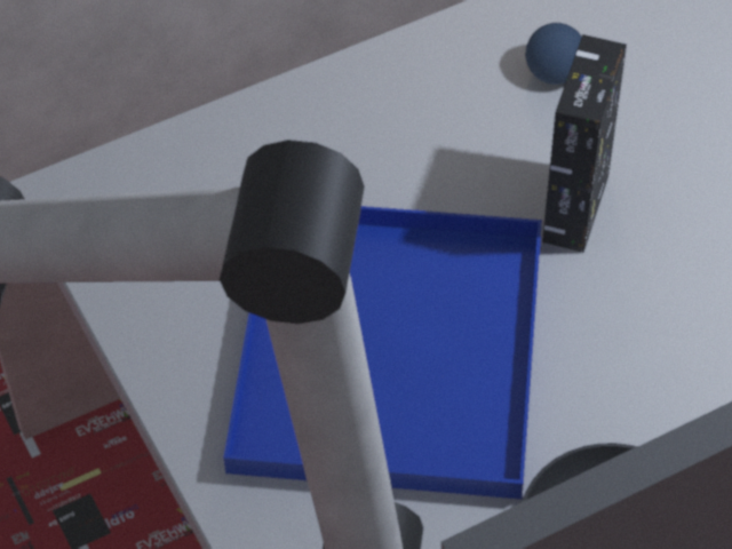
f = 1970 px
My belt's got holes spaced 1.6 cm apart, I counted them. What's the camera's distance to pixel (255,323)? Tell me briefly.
The z-distance from the camera to pixel (255,323) is 166.5 cm.

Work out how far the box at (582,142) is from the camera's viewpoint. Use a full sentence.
Measured from the camera, the box at (582,142) is 159.6 cm away.

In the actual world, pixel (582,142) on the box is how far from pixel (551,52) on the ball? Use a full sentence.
The segment joining pixel (582,142) on the box and pixel (551,52) on the ball has a length of 21 cm.

